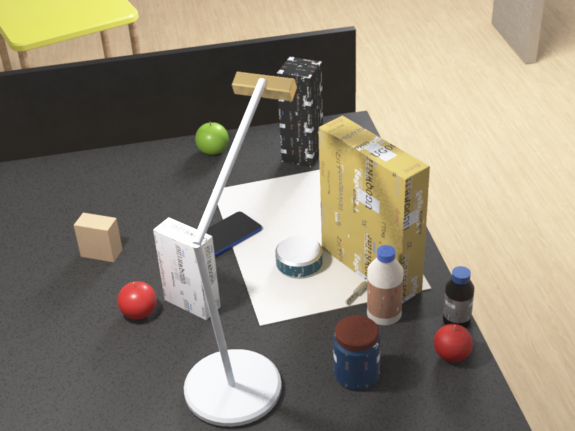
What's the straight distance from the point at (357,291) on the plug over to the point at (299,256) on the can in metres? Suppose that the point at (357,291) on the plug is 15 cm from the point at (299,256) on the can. 0.15 m
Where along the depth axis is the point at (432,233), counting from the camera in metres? 3.51 m
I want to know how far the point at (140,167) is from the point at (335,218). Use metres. 0.63 m
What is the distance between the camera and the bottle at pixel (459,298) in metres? 1.84 m
